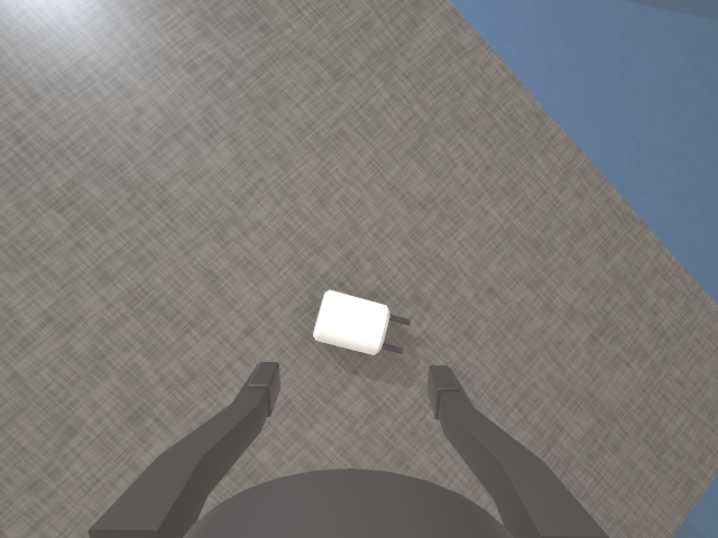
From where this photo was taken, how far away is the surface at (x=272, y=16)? 22.5 centimetres.
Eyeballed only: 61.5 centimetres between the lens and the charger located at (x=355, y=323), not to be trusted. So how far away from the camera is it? 20 centimetres.
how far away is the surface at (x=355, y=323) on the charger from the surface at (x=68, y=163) 20.2 centimetres.
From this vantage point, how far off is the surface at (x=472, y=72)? 24.4 centimetres.
